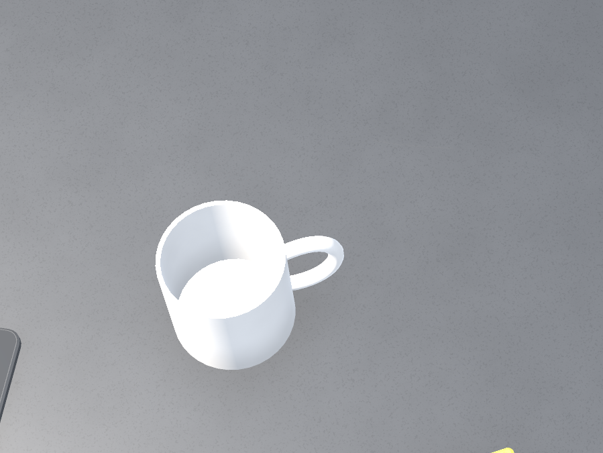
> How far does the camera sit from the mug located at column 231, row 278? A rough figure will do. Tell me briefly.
Maybe 120 centimeters.
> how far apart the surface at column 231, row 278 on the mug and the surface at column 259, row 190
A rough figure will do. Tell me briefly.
Around 7 centimeters.
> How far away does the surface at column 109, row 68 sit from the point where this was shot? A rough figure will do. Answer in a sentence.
The camera is 128 centimeters from the surface at column 109, row 68.
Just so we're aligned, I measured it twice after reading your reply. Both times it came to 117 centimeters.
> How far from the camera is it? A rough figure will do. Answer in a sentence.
That's 117 centimeters.
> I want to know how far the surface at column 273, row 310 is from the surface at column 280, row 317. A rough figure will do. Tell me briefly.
Straight line: 2 centimeters.
